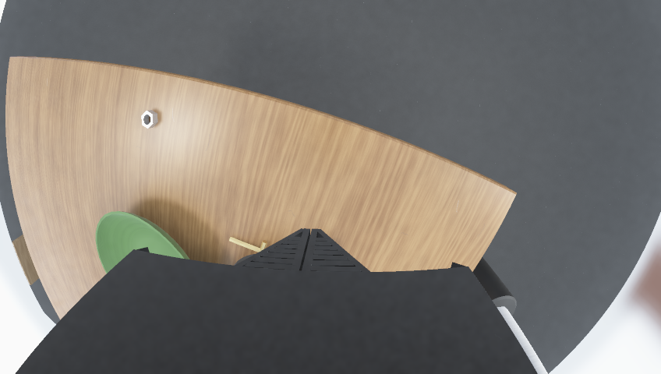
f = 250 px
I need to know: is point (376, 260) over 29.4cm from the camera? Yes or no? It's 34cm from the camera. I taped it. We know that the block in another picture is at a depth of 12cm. yes
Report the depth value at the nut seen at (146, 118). approximately 27cm
